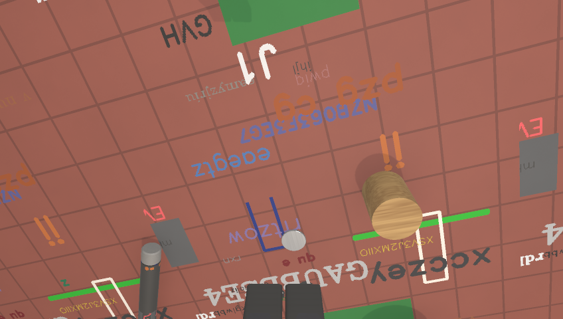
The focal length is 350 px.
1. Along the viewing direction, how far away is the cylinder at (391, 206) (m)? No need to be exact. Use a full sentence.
Along the camera's viewing axis, the cylinder at (391, 206) is 0.23 m out.
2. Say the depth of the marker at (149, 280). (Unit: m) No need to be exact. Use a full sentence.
The camera is separated from the marker at (149, 280) by 0.3 m.
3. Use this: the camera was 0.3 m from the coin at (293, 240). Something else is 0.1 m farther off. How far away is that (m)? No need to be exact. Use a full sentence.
That comes to 0.4 m.
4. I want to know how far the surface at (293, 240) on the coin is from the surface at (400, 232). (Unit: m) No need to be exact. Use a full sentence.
The segment joining the surface at (293, 240) on the coin and the surface at (400, 232) has a length of 0.09 m.
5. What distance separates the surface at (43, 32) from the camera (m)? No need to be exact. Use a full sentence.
Measured from the camera, the surface at (43, 32) is 0.24 m away.
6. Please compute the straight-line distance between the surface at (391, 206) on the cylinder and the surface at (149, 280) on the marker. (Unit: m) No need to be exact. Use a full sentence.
From the surface at (391, 206) on the cylinder to the surface at (149, 280) on the marker it is 0.21 m.
